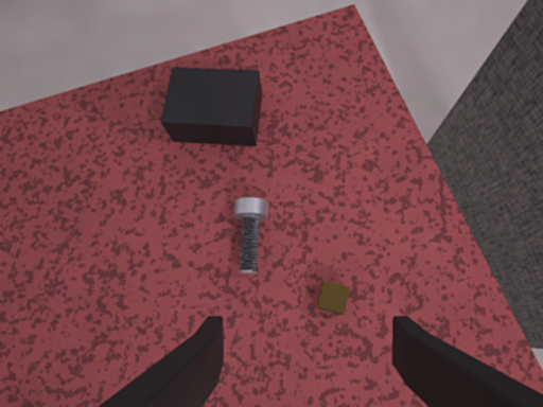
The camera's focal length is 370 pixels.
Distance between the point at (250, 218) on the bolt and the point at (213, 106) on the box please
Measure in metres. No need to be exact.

Roughly 0.14 meters.

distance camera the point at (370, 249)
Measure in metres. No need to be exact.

Roughly 0.41 meters.

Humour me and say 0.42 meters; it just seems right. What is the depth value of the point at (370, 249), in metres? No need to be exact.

Roughly 0.41 meters.

